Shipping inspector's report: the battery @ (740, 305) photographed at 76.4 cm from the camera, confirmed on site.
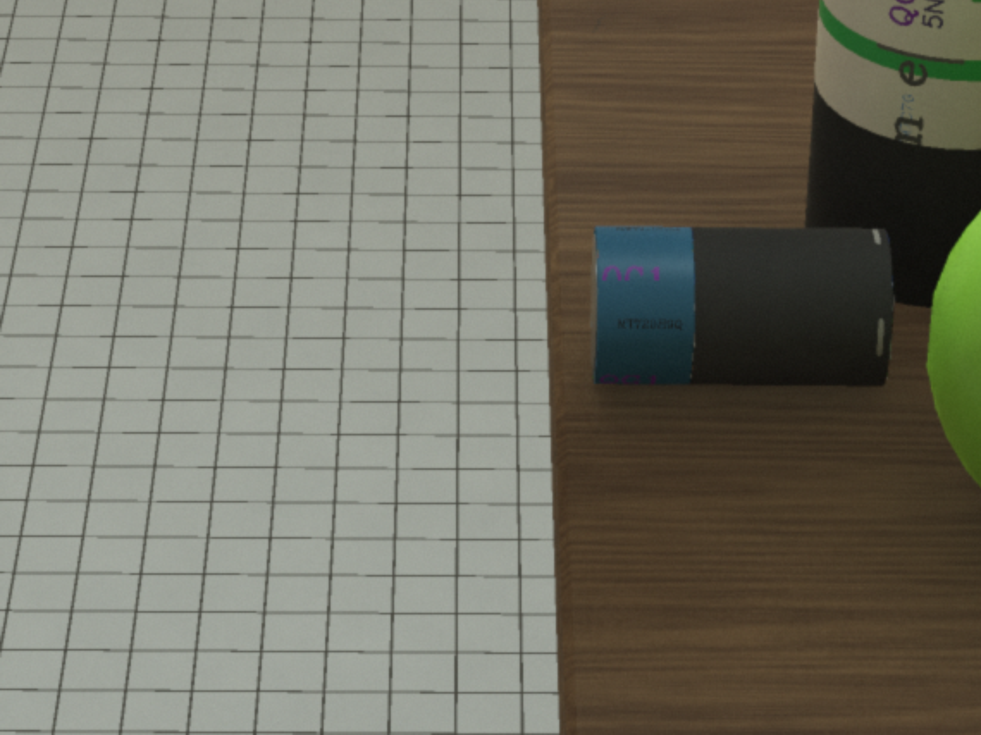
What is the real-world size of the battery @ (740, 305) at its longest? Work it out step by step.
Distance from the camera = 76.4 cm (your figure)
Edge pixels: (590, 305), (892, 307)
Span in pixels = √((892 − 590)² + (307 − 305)²) = 302 px
Focal length ≈ 3730 px
Actual span = distance from the camera × span in pixels / focal length = 76.4 × 302 / 3730 = 6.2 cm
